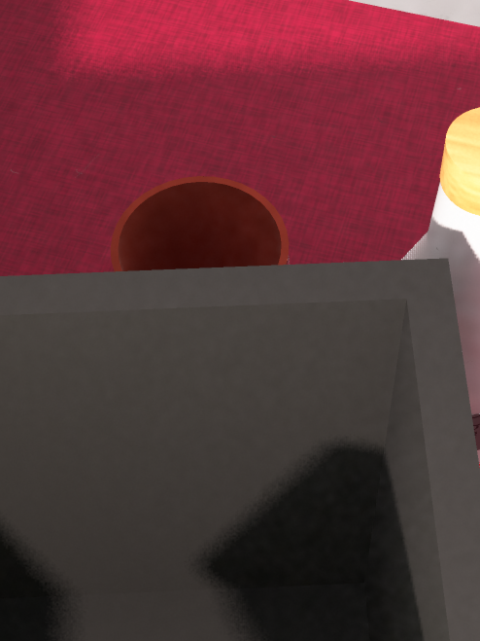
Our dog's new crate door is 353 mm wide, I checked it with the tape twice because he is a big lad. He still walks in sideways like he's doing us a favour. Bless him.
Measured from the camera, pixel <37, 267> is 665 mm away.
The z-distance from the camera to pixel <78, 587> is 560 mm.
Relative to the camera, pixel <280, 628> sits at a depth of 558 mm.
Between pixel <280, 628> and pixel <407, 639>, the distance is 146 mm.
